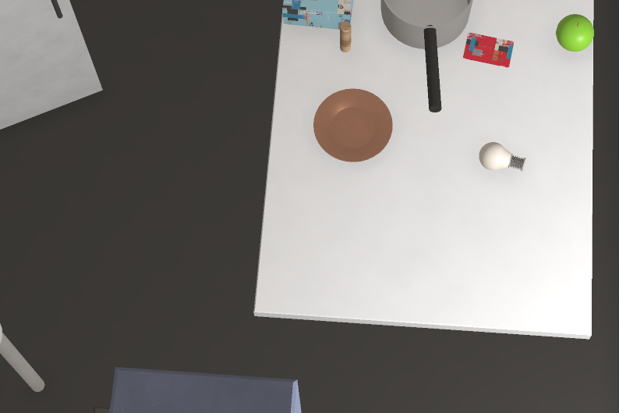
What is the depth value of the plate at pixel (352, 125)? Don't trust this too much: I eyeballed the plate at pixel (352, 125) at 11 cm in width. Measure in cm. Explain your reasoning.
True size ≈ 13.9 cm
Opposite edges: (326, 98), (379, 152)
Size in pixels = √((379 - 326)² + (152 - 98)²) = 76 px
Focal length ≈ 1490 px
Distance = focal length × true size / size in pixels = 1490 × 13.9 / 76 = 272.5 cm
